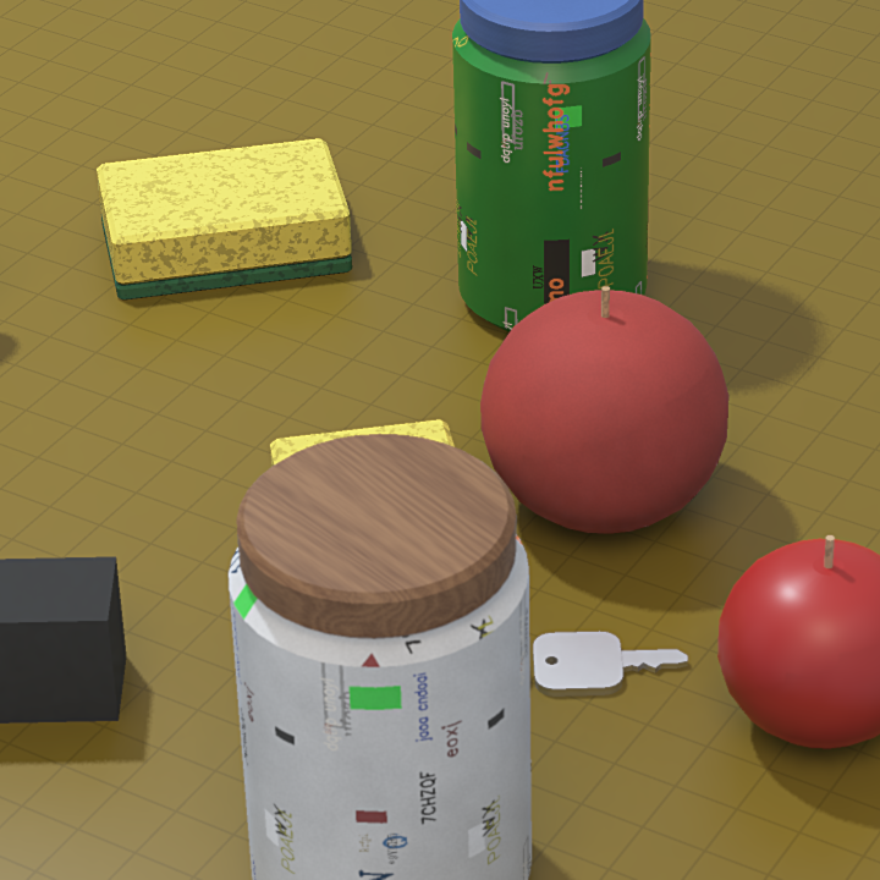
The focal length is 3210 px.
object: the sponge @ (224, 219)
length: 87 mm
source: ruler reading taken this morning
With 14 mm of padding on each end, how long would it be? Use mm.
115 mm
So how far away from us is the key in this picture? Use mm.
978 mm
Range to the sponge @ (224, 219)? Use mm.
1144 mm
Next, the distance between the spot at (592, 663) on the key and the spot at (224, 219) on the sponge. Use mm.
256 mm
